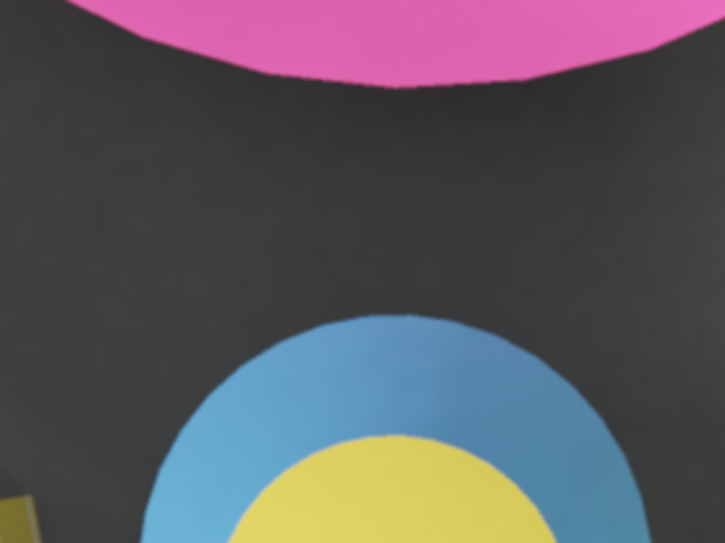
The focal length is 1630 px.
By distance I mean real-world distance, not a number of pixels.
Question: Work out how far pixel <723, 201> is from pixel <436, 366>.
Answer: About 5 inches

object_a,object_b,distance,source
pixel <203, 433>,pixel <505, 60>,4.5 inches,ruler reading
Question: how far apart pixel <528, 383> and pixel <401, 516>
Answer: About 1.8 inches

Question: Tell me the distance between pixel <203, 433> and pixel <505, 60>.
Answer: 4.5 inches

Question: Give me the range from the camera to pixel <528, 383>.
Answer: About 7.3 inches

